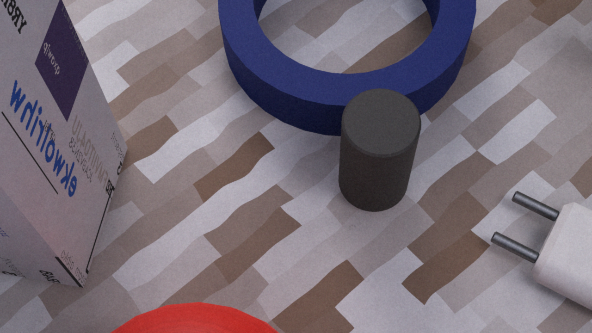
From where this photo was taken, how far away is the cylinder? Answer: 27 centimeters
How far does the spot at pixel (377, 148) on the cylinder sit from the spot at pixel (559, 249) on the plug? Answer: 7.7 centimeters
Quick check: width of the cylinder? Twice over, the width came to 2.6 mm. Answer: About 2.6 centimeters, going by the photo. Is 2.6 mm a typo?
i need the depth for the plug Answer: 28.6 centimeters
